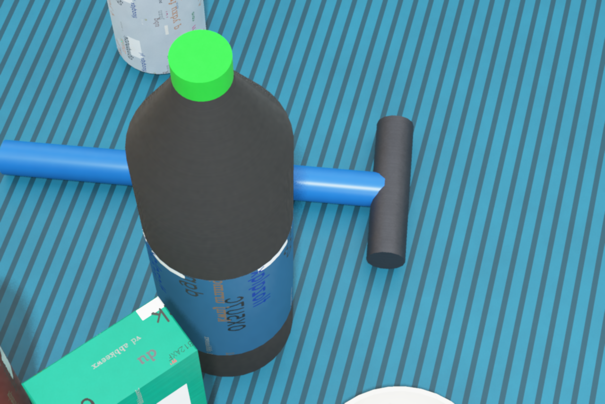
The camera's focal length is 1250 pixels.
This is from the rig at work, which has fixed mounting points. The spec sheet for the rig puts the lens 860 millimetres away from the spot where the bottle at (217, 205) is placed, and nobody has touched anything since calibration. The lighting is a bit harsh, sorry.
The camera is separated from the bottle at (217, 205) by 860 millimetres.
